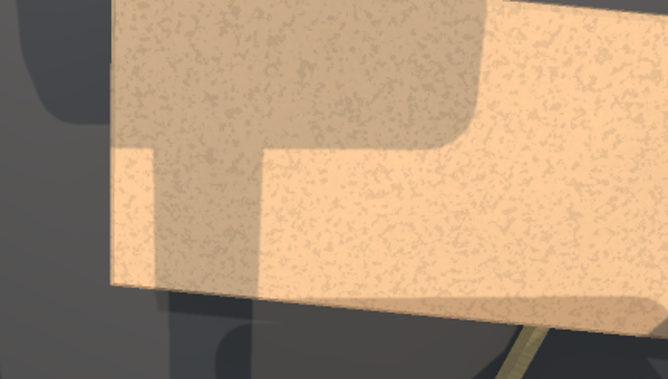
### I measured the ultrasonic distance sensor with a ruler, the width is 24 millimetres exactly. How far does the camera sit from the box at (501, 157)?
99 millimetres

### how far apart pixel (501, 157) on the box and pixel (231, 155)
36 millimetres

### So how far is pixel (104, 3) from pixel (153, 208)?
36 millimetres

